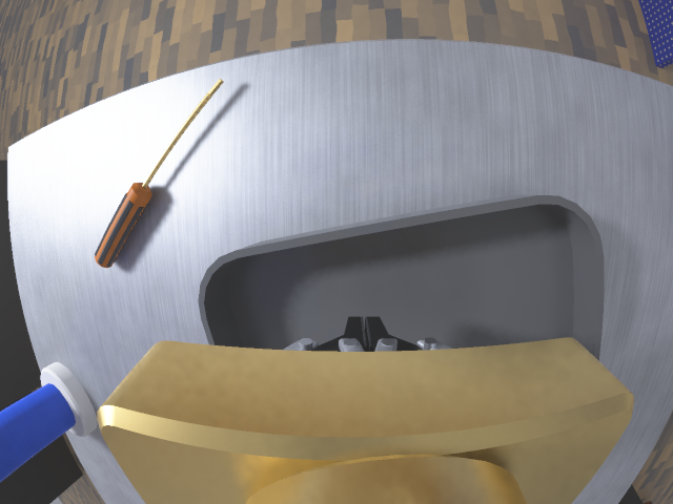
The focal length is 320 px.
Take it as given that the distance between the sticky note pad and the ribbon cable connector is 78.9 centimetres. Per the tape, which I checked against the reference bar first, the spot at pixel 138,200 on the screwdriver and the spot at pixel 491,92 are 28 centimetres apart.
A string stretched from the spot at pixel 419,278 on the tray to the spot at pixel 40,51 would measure 341.6 centimetres.
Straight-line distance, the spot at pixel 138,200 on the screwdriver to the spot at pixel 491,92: 28 centimetres.
